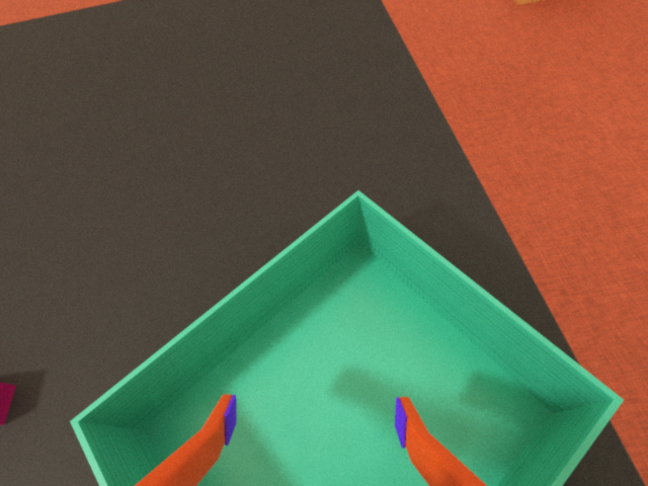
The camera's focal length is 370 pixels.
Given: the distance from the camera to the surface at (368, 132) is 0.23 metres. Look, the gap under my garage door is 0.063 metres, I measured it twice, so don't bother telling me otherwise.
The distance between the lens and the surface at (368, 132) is 0.23 metres.
